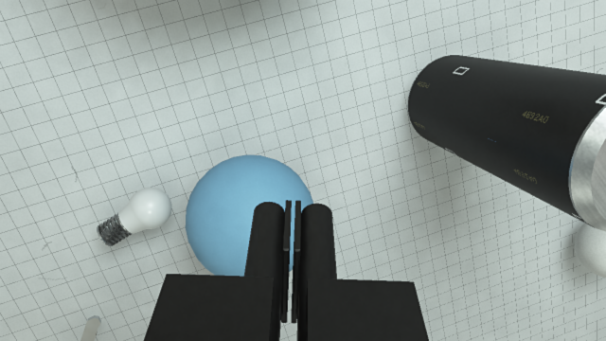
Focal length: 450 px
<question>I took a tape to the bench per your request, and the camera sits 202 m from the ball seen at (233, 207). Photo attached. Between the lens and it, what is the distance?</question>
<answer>202 m can't be right. It looks like about 202 millimetres.</answer>
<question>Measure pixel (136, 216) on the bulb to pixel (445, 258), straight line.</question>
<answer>Approximately 203 millimetres</answer>
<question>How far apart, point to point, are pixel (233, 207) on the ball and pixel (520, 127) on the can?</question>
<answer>Approximately 123 millimetres</answer>
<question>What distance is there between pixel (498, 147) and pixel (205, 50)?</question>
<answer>Approximately 150 millimetres</answer>
